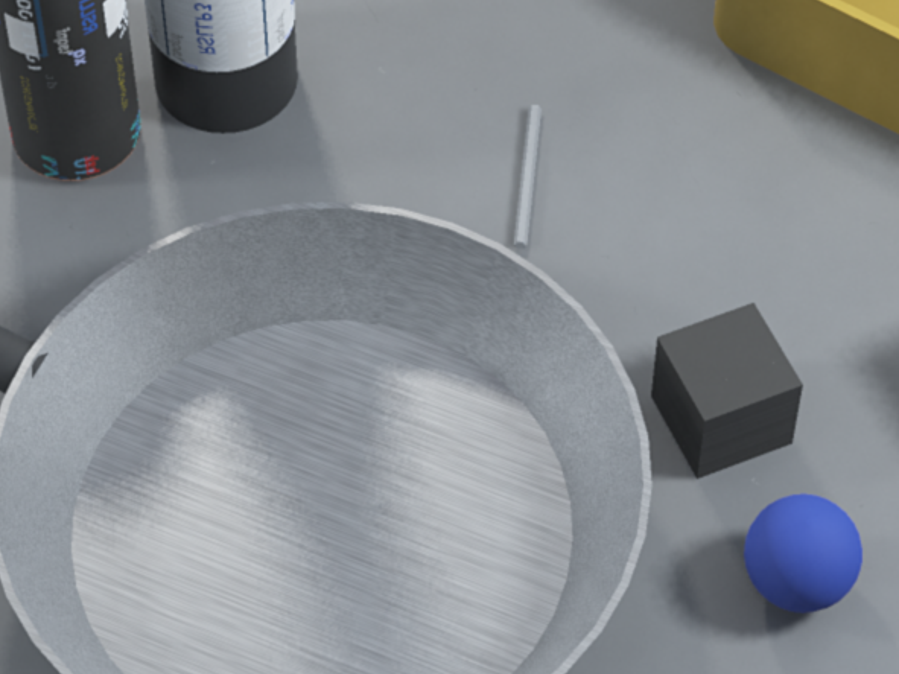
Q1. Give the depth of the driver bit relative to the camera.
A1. 119.1 cm

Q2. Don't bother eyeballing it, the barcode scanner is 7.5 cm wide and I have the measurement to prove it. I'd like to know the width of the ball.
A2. 4.2 cm

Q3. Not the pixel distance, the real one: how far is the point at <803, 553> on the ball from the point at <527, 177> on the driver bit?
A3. 22 cm

